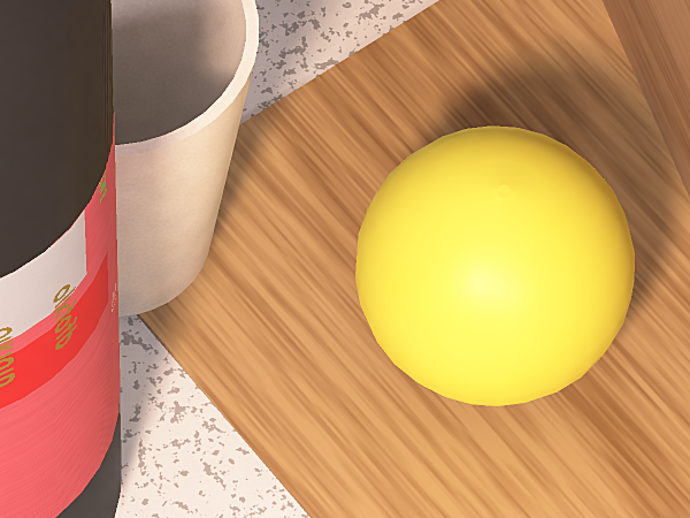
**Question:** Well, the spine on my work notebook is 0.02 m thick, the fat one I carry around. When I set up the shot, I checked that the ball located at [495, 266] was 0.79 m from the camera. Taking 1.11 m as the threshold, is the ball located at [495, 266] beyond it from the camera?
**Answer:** no

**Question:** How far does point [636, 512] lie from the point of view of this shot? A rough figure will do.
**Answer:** The camera is 0.82 m from point [636, 512].

